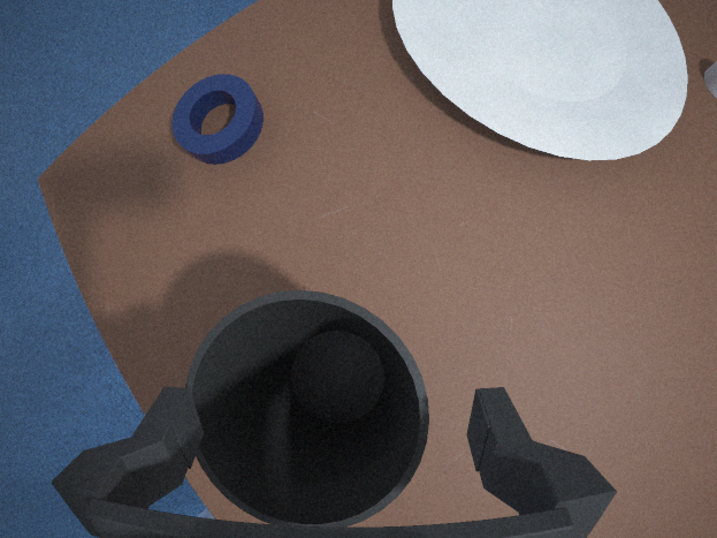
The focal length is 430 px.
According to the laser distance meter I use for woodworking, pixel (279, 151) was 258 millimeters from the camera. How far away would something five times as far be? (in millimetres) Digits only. 1290
